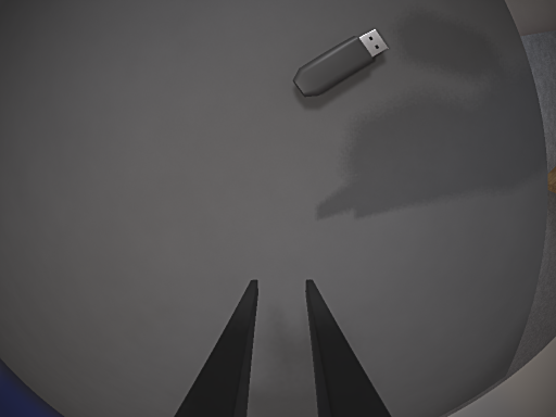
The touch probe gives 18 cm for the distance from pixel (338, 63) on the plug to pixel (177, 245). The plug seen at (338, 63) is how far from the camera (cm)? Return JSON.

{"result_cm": 13.5}

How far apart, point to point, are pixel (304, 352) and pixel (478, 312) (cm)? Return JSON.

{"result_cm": 23.3}

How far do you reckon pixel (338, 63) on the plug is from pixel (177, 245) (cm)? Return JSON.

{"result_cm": 18}

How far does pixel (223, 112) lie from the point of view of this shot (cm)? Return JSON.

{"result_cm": 15.6}

